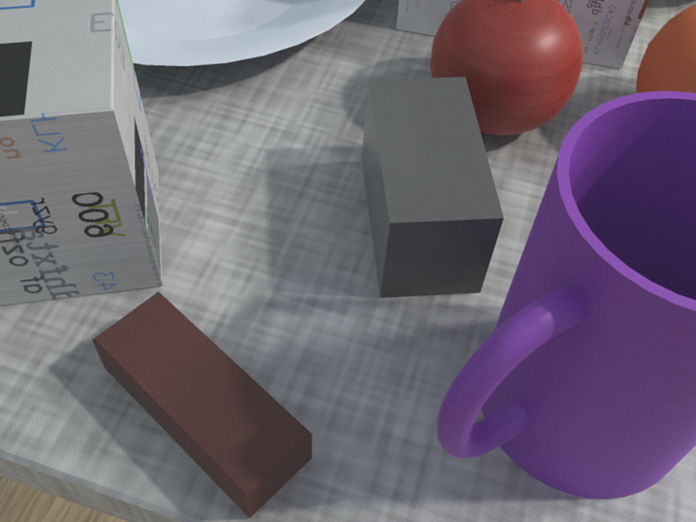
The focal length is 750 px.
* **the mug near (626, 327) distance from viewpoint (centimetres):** 18.3
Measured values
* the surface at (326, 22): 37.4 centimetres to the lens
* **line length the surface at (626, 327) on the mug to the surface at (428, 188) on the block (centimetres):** 11
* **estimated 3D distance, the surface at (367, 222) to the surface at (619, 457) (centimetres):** 14.4
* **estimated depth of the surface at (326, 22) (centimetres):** 37.4
